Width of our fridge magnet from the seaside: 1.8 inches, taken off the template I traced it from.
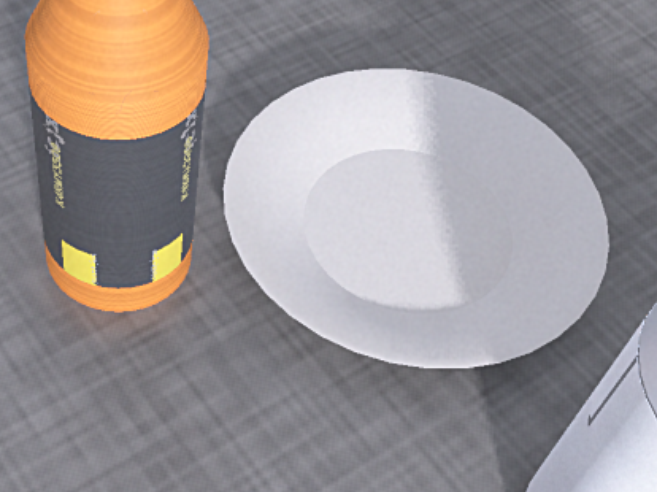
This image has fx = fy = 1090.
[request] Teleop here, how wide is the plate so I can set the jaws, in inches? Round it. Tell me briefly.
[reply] The physical width of the plate comes out to 6 inches.
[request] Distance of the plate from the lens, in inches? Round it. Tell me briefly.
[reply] The camera is separated from the plate by 17 inches.
